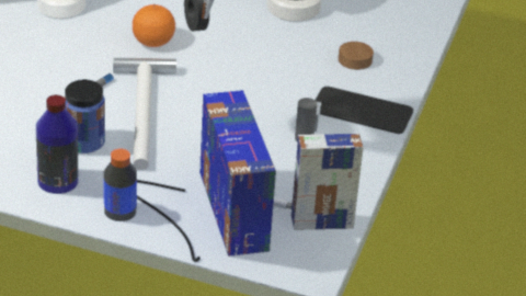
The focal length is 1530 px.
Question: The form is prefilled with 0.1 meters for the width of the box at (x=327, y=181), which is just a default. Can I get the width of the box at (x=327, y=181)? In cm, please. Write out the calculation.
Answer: Depth: about 227.3 cm
Opposite edges: (294, 179), (358, 184)
Span in the image = sqrt((358 - 294)^2 + (184 - 179)^2) = 64 px
Physical span = depth * span in the image / focal length = 227.3 * 64 / 1530 = 9.5 cm
